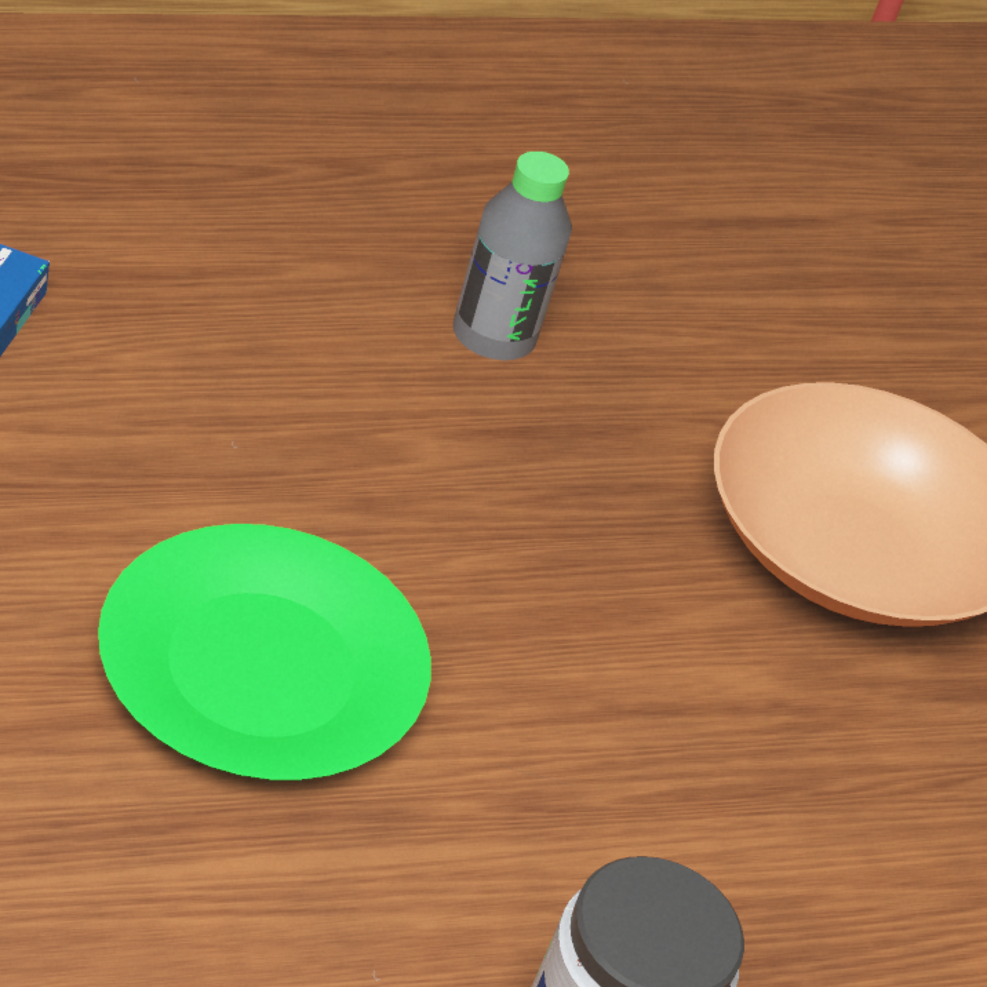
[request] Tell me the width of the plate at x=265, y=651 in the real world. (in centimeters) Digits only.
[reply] 16.9
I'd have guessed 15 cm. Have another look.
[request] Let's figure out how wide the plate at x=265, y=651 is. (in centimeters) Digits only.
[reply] 16.9
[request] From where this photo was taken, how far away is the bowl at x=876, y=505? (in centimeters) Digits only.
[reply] 130.1
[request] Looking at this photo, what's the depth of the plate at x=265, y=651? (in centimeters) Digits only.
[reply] 116.1
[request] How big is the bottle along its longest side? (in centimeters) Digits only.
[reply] 13.1
